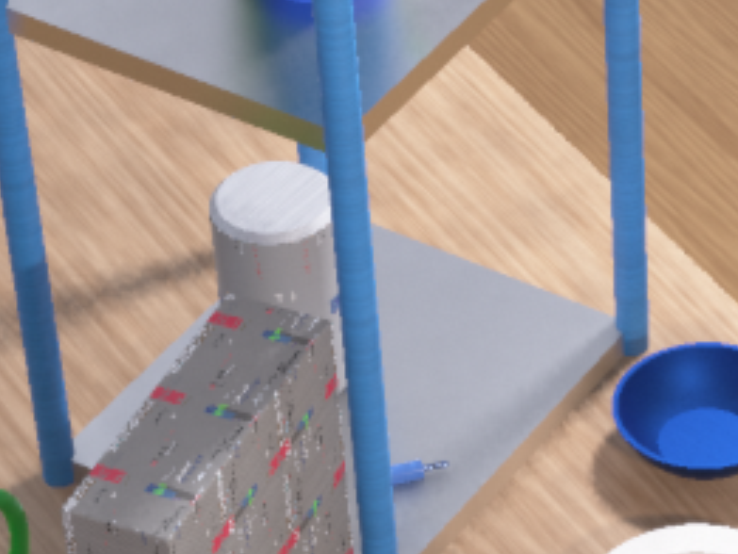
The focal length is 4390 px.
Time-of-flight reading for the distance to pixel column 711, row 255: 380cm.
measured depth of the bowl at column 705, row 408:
249cm
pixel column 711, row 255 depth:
380cm
